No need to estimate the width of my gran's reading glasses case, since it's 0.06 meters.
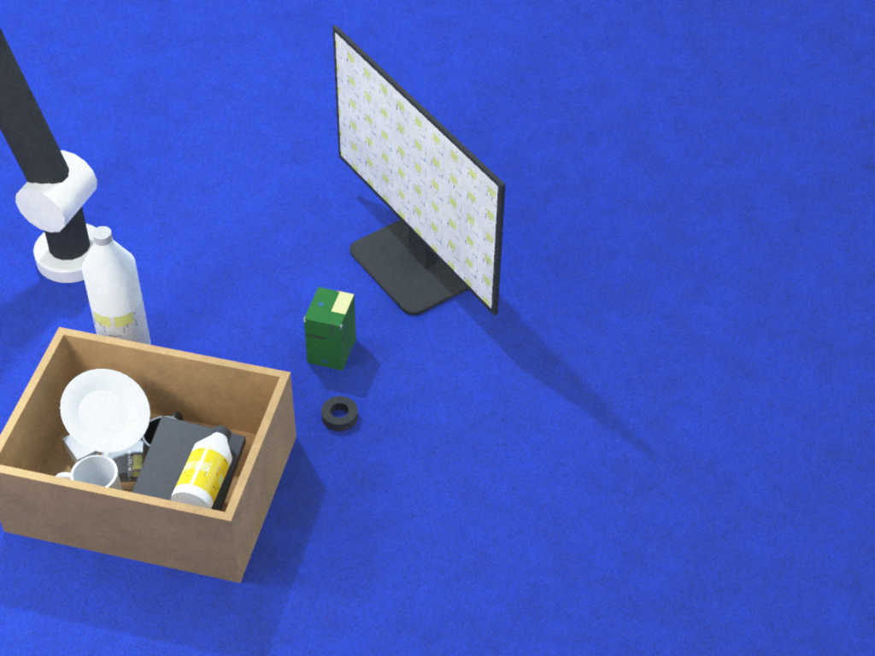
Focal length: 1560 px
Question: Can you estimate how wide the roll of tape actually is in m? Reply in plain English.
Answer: 0.06 meters

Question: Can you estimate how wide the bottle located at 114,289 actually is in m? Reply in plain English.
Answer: I'd estimate 0.09 meters.

